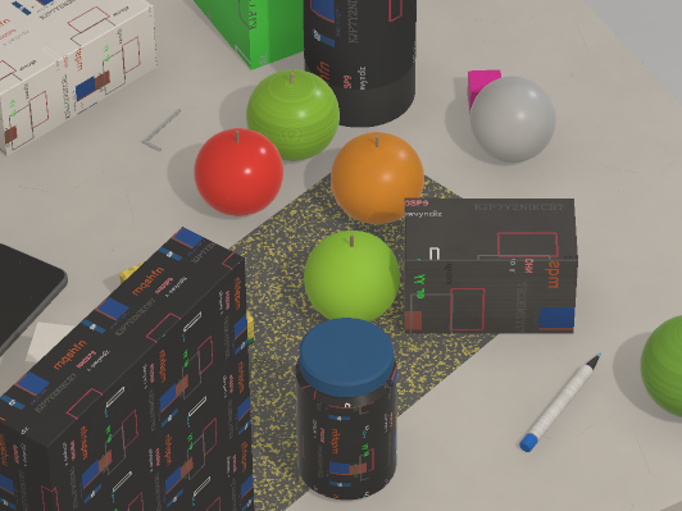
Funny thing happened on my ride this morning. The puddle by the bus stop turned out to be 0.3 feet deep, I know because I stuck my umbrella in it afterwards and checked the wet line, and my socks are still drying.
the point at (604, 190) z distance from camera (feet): 7.9
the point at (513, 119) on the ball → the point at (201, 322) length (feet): 1.7
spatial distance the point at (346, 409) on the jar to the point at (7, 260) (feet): 1.2
